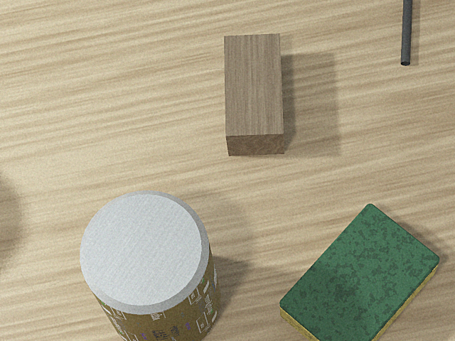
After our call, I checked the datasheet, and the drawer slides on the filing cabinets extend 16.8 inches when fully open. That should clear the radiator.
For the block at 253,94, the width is 1.5 inches.
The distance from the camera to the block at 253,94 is 29.4 inches.
